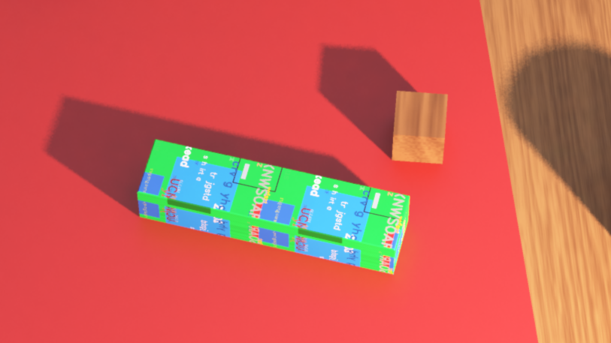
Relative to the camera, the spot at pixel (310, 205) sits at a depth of 6 feet.
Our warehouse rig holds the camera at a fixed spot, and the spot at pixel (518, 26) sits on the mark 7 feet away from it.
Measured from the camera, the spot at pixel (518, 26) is 7 feet away.
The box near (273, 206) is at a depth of 7 feet.
